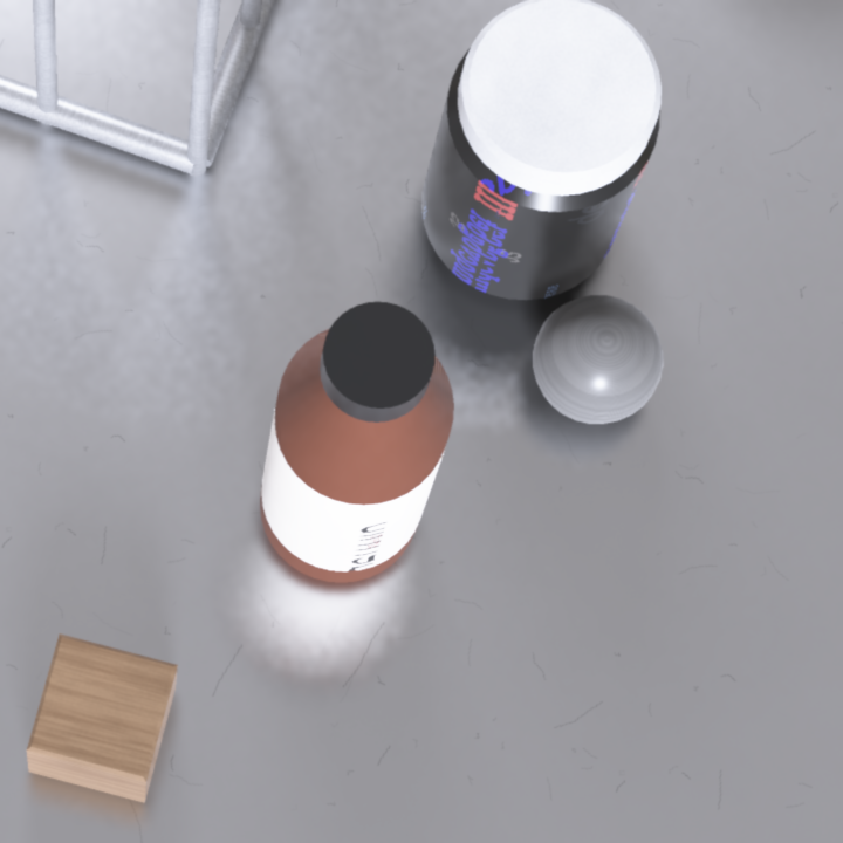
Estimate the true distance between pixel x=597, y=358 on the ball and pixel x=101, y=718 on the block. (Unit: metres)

Around 0.186 metres

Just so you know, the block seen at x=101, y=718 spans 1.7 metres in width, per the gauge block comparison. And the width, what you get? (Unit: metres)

About 0.037 metres, going by the photo. Is 1.7 metres a typo?

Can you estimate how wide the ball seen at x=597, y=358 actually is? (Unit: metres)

Around 0.039 metres

